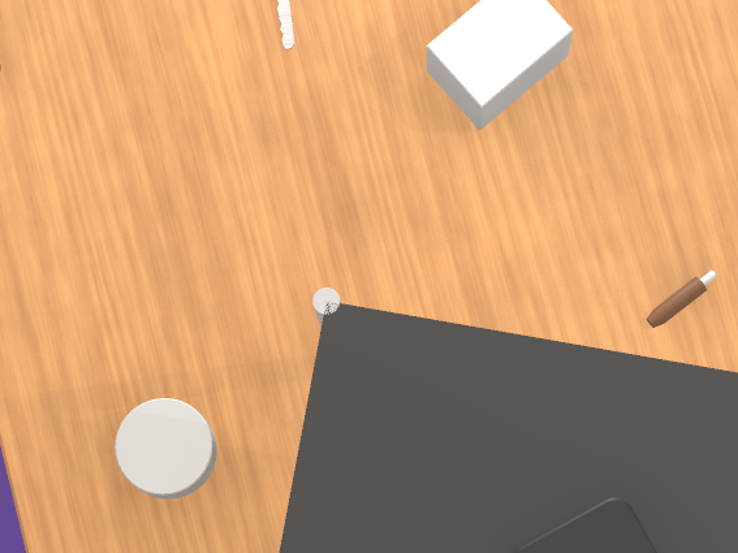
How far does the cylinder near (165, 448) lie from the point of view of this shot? The camera is 1.53 metres from the cylinder near (165, 448).
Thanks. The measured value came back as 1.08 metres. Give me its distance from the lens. The camera is 1.08 metres from the cylinder near (165, 448).
